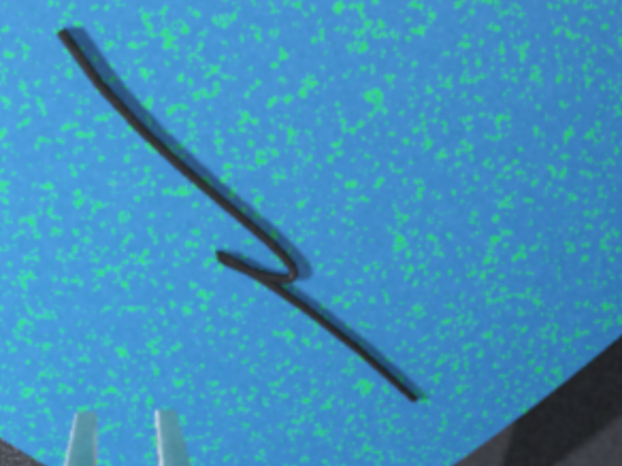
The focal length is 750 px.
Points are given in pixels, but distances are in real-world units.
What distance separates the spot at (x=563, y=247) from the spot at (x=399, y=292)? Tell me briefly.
About 9.9 cm.
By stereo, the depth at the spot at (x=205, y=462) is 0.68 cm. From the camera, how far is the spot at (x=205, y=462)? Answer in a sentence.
It looks closer to 43.2 cm, so I'd double-check that 0.68 cm.
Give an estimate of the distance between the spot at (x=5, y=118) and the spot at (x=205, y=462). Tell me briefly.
Roughly 23.9 cm.
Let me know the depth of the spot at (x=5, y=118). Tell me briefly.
Estimated at 30.6 cm.
